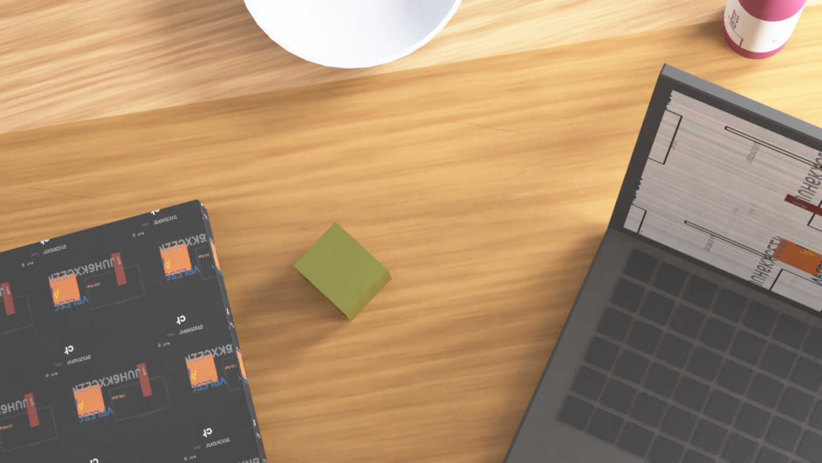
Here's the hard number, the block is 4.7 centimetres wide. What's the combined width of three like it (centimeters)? 14.1 centimetres.
